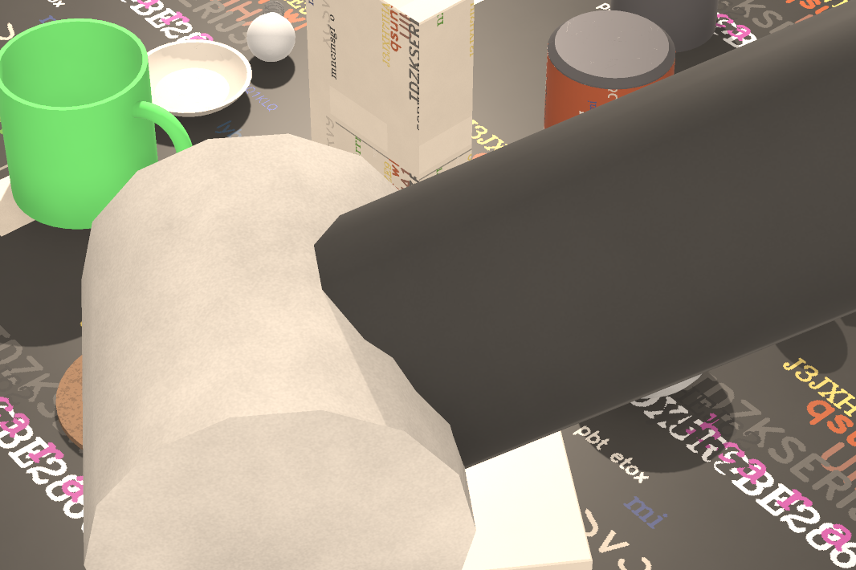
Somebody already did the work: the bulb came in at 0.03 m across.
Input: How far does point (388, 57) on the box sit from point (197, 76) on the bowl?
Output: I get 0.25 m.
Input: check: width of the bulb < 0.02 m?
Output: No.
